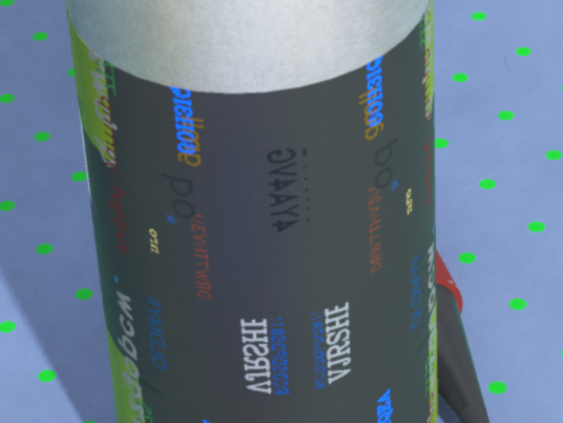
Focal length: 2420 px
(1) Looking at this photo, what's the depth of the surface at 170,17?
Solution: 37.6 cm
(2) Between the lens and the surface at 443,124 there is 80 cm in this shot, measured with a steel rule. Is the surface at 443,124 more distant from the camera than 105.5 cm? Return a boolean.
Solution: false
